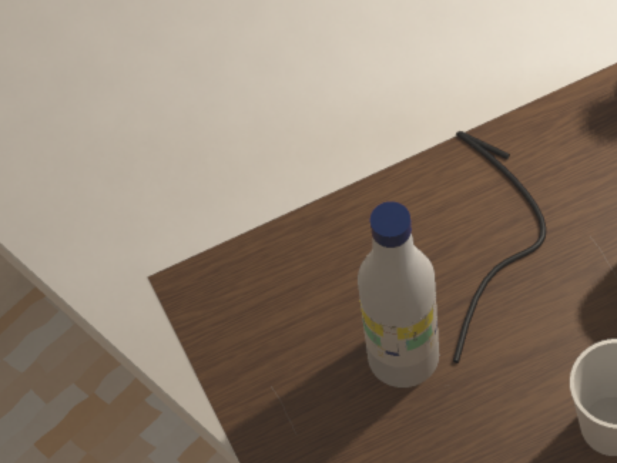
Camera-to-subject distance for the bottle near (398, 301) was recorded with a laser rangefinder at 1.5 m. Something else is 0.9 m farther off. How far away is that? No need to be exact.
2.4 m
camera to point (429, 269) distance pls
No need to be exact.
1.5 m
